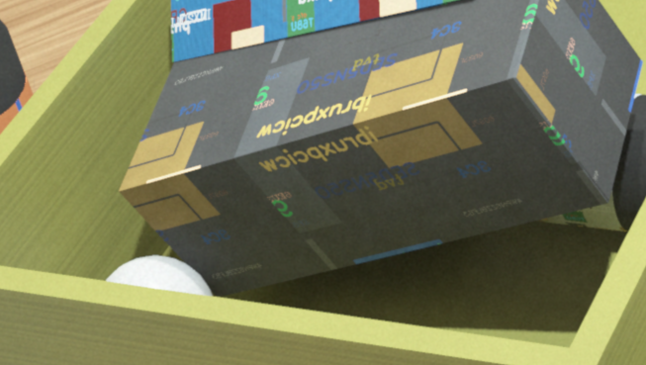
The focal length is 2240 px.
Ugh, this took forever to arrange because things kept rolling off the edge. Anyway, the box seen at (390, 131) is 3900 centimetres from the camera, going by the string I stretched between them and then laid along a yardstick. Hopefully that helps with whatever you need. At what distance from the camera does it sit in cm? About 88 centimetres, going by the photo. Is 3900 centimetres a typo?
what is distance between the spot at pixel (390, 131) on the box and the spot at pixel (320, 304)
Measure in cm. 14.2 centimetres
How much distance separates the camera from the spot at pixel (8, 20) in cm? 125.8 centimetres
